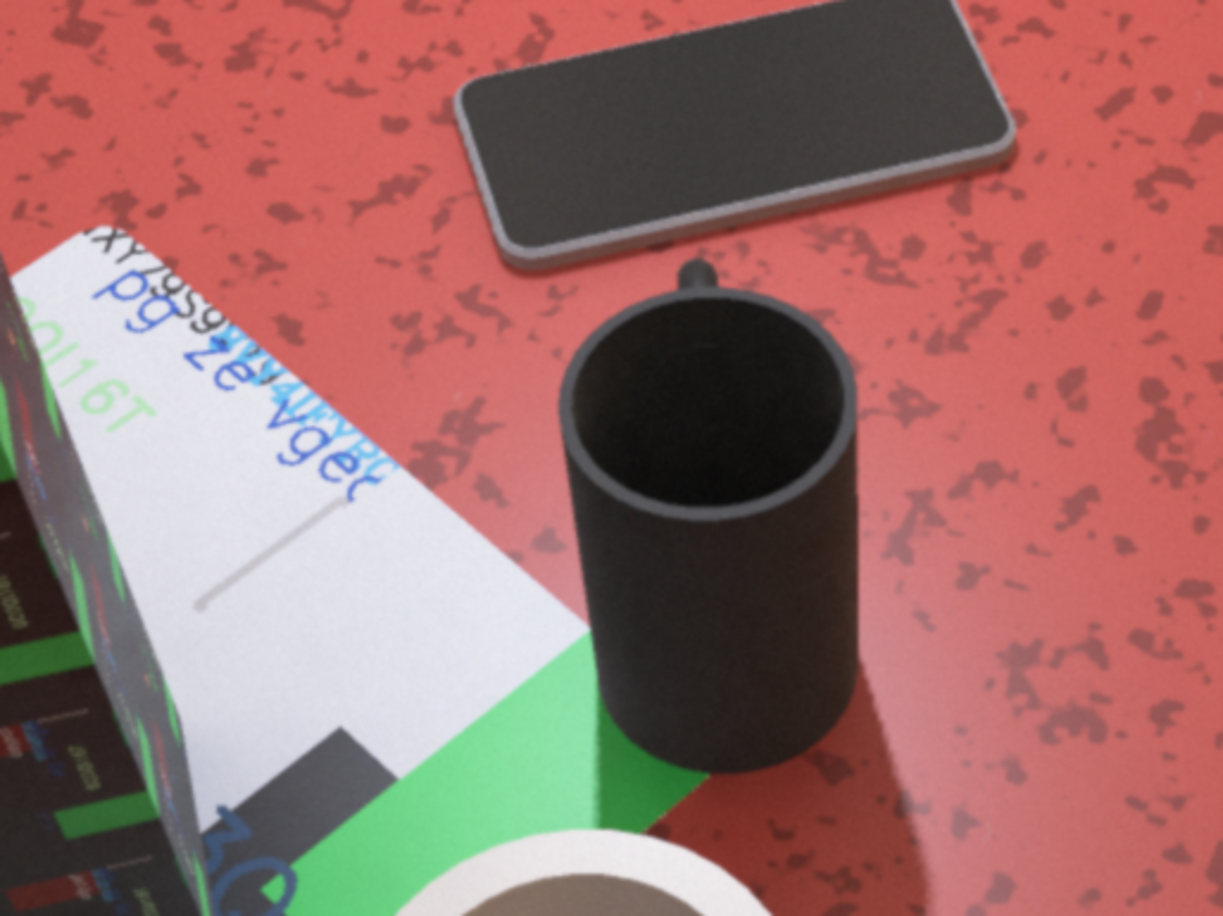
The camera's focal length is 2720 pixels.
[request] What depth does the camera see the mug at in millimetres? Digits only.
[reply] 601
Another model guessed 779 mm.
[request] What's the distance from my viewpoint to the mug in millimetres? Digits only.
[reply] 601
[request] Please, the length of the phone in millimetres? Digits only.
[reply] 150
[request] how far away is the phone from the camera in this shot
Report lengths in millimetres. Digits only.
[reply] 775
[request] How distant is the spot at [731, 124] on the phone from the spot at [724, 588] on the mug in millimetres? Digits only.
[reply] 224
